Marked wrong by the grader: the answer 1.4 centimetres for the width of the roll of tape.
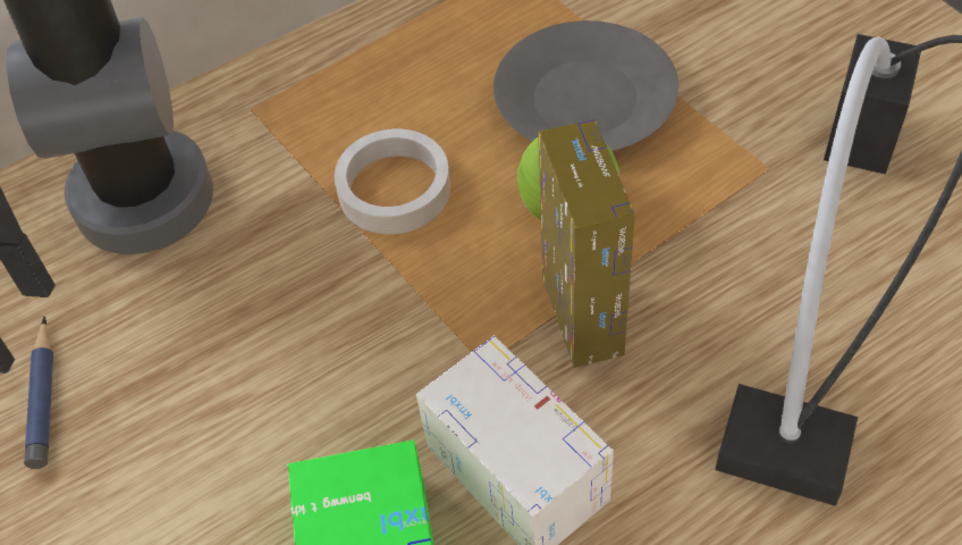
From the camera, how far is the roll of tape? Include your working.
Physical span ~ 9.6 cm
Edge pixels: (335, 181), (449, 181)
Span in the image = 449 - 335 = 114 px
Focal length ~ 1160 px
Distance from the camera = focal length * physical span / span in the image = 1160 * 9.6 / 114 = 97.7 cm
